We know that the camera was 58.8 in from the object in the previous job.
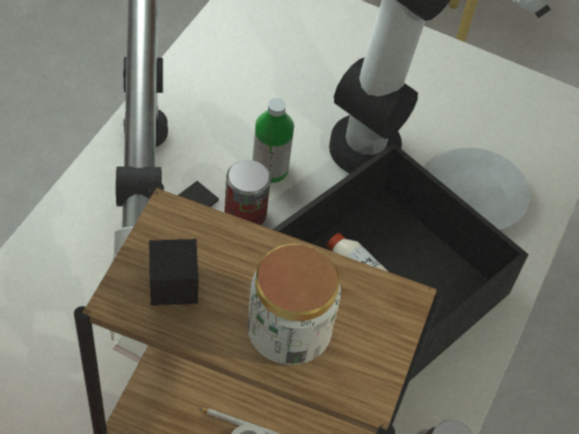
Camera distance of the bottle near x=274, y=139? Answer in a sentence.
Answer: Along the camera's viewing axis, the bottle near x=274, y=139 is 69 in out.
